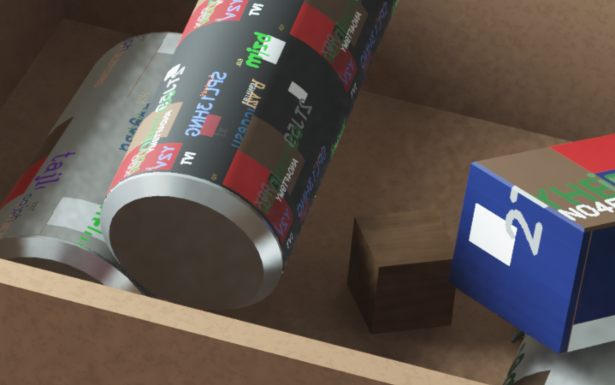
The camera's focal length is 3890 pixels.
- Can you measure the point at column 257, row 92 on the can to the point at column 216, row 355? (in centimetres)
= 11.9
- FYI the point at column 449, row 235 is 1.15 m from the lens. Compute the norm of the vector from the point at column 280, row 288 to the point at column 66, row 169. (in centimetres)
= 9.4
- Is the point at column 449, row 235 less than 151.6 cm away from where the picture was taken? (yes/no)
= yes
